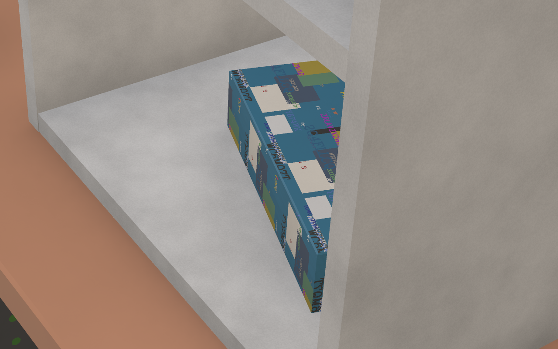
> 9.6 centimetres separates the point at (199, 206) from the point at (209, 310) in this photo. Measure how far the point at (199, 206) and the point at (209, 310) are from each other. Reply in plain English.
No need to estimate: it's 9.6 centimetres.
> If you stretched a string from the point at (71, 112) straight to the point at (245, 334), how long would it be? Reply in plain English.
I get 25.2 centimetres.
